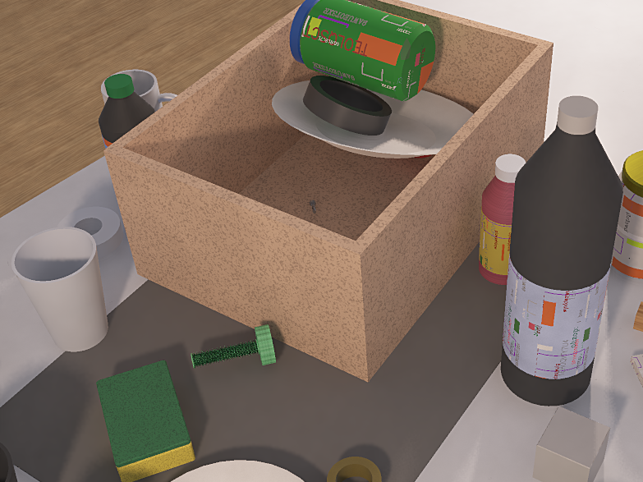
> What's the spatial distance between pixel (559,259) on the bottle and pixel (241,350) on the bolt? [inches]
Around 13.3in
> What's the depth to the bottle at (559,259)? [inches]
Around 31.1in
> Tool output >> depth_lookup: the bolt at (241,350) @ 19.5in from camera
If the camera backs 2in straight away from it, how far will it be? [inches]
21.5in
